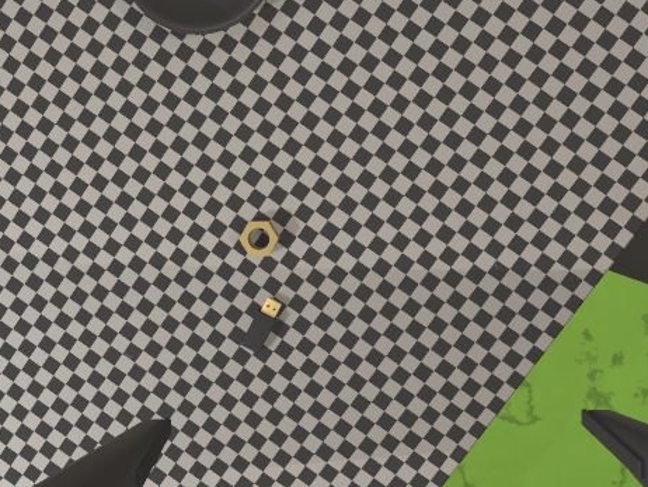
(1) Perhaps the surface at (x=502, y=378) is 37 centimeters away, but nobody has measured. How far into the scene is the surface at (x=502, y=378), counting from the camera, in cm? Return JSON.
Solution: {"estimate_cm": 44}
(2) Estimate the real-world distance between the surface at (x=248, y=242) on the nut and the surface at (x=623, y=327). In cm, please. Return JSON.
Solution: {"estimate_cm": 99.8}
